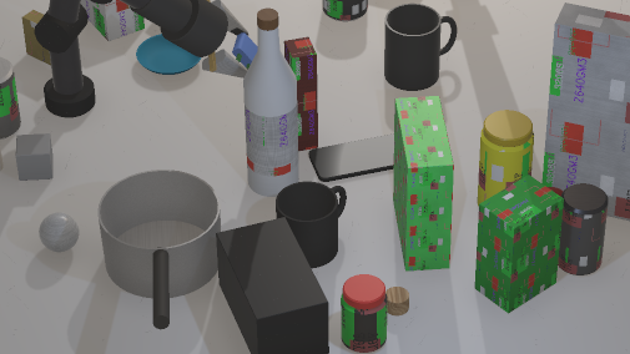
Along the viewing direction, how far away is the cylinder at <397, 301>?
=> 2.86m
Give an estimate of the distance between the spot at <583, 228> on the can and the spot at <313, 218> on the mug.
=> 0.4m
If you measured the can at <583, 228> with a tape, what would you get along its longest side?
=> 0.13m
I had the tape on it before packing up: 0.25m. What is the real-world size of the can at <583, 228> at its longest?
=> 0.25m
